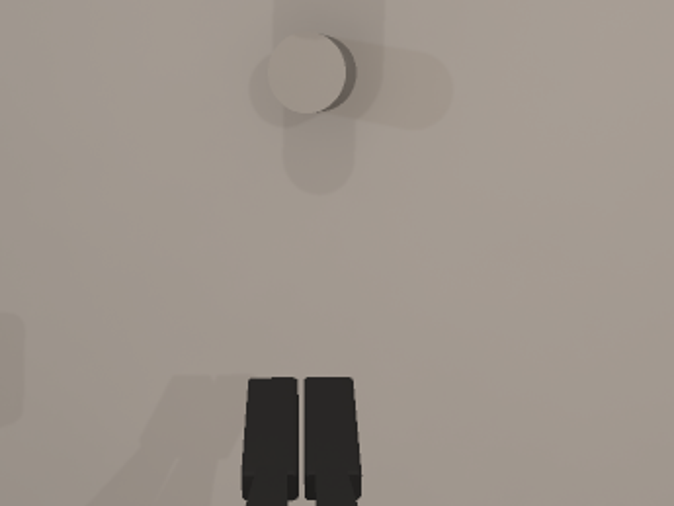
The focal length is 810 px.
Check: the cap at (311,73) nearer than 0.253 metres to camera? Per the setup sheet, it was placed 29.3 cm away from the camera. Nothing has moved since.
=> No
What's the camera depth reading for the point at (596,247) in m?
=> 0.309 metres
